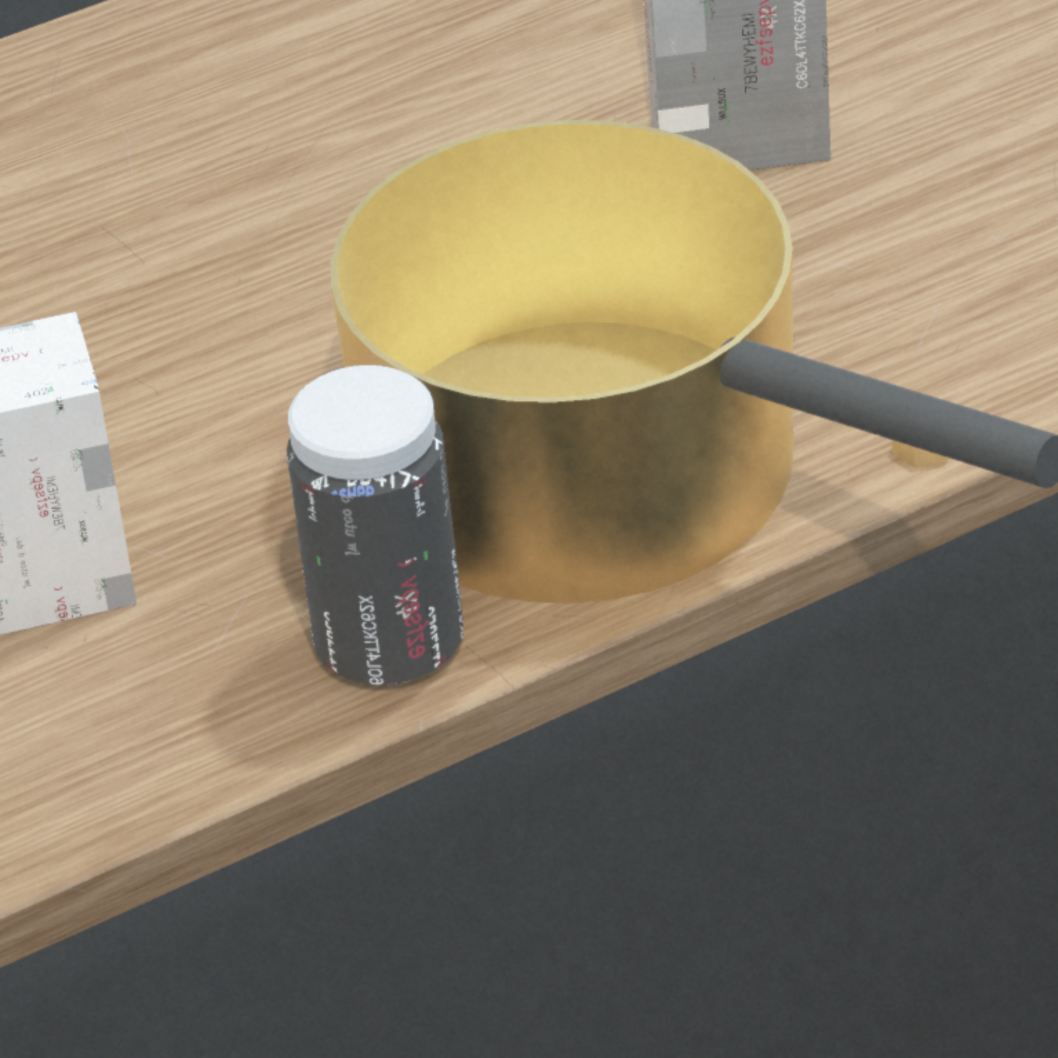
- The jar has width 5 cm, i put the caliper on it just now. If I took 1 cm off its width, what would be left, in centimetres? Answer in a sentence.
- That comes to 4 cm.
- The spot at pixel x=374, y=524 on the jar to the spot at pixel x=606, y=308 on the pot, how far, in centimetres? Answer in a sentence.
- A straight line from the spot at pixel x=374, y=524 on the jar to the spot at pixel x=606, y=308 on the pot would be 21 cm long.
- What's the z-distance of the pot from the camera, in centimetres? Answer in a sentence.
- Along the camera's viewing axis, the pot is 157 cm out.
